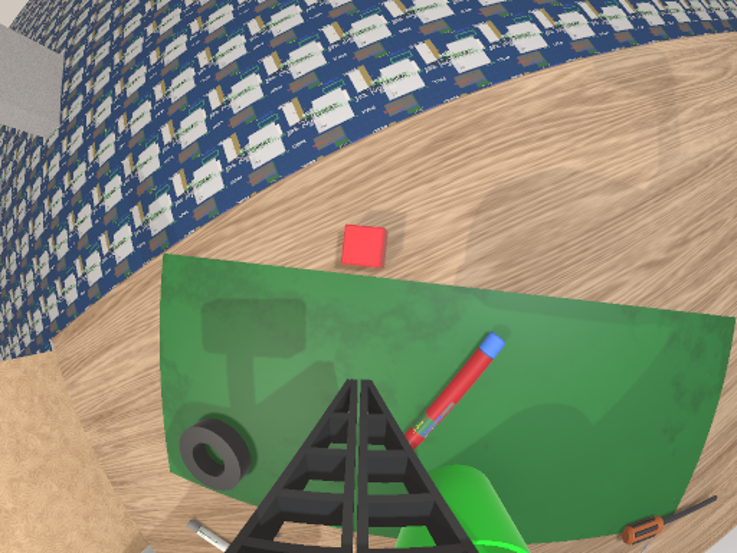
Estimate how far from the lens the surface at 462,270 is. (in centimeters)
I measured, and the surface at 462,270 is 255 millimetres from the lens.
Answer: The camera is 25.5 cm from the surface at 462,270.
